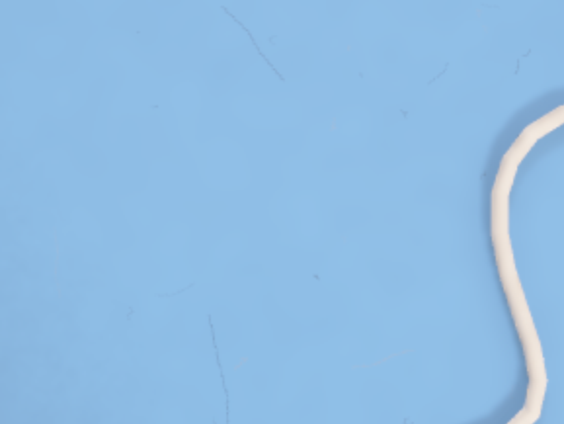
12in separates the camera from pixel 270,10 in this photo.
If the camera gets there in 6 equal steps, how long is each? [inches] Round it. 2in.
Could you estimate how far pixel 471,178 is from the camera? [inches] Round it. Roughly 12in.
